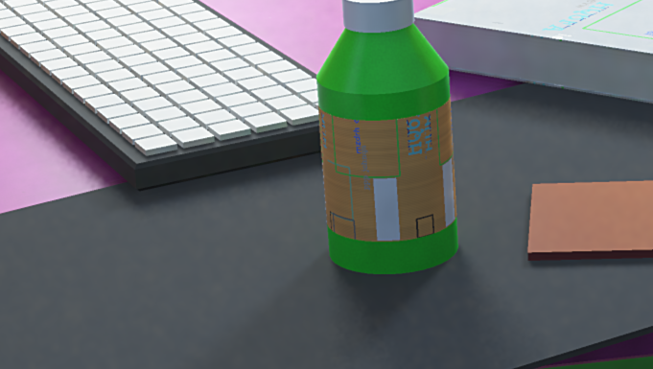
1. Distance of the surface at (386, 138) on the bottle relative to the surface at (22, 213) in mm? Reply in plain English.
Straight-line distance, the surface at (386, 138) on the bottle to the surface at (22, 213): 209 mm.
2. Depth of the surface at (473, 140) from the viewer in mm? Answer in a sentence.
Seen from the camera, the surface at (473, 140) lies at a depth of 1166 mm.
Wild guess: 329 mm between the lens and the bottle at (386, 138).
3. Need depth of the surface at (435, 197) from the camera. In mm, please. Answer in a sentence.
The surface at (435, 197) sits 1010 mm from the camera.
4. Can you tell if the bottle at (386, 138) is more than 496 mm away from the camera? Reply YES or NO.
YES
